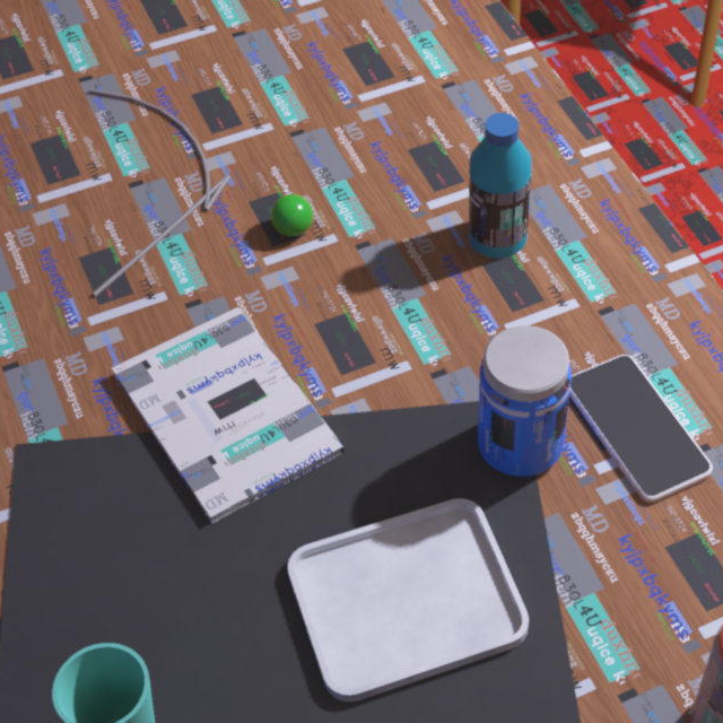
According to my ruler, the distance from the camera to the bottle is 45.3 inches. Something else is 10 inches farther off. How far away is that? 55.3 inches.
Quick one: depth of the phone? Roughly 43.4 inches.
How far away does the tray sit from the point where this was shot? Roughly 39.9 inches.
